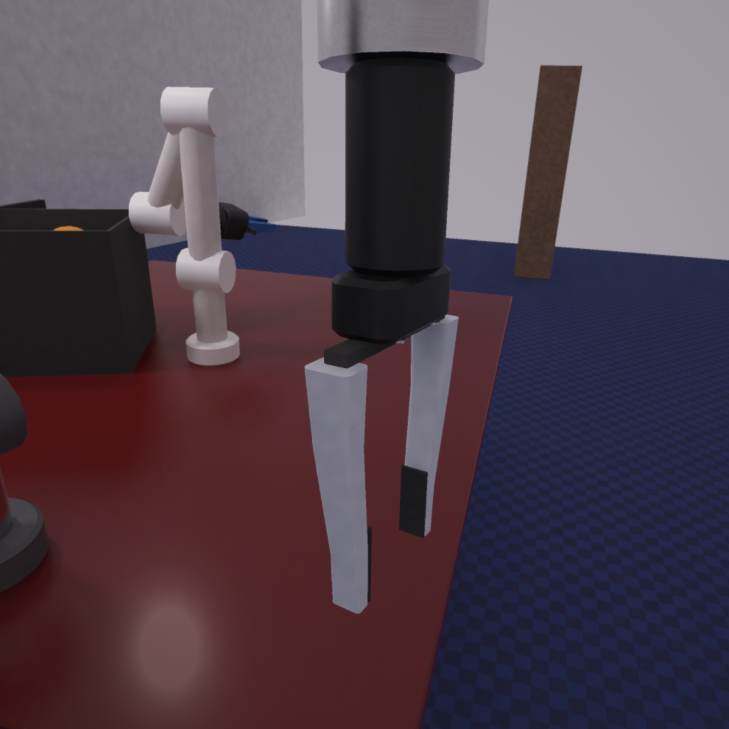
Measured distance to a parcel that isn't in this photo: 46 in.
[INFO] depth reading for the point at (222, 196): 197.9 in.
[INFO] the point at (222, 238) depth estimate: 41.2 in.
